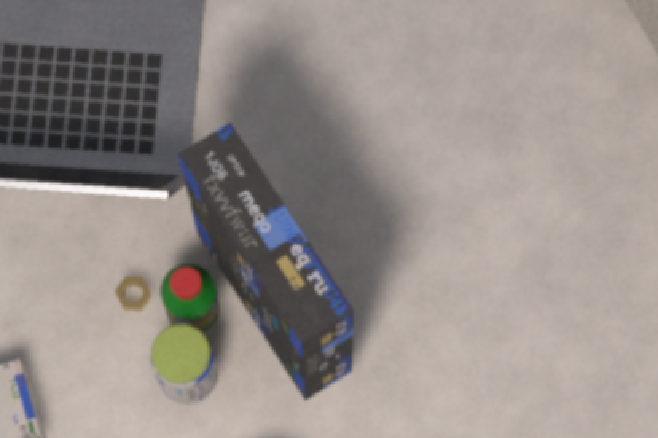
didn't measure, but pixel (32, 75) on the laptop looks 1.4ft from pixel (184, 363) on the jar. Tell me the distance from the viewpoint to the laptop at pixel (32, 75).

I'd say 7.9ft.

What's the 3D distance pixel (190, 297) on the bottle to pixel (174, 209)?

It's about 0.5ft.

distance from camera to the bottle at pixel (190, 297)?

Around 7.3ft.

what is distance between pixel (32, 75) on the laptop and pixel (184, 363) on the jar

1.3ft

